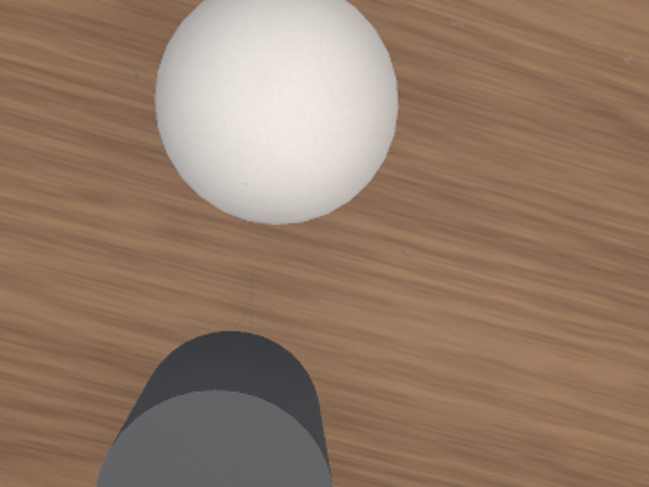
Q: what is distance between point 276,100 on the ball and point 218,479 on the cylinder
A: 75 mm
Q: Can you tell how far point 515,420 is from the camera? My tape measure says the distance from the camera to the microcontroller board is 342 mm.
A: 205 mm
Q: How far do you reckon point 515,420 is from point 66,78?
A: 146 mm
